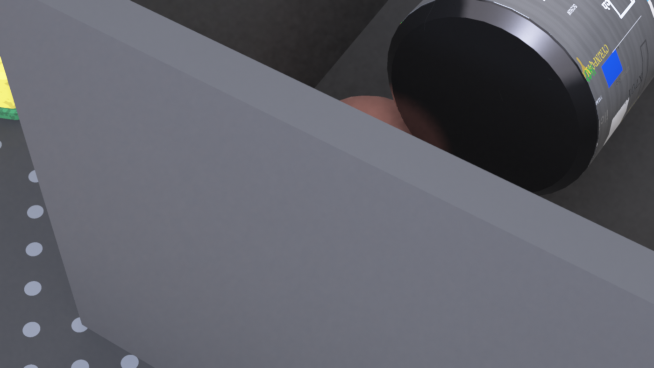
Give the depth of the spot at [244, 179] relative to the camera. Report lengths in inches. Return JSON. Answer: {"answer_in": 11.4}
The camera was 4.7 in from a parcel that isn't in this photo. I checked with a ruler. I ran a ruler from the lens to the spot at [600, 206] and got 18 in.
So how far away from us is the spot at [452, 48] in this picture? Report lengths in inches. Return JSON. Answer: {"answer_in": 14.6}
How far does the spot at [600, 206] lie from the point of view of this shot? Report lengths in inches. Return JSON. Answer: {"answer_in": 18}
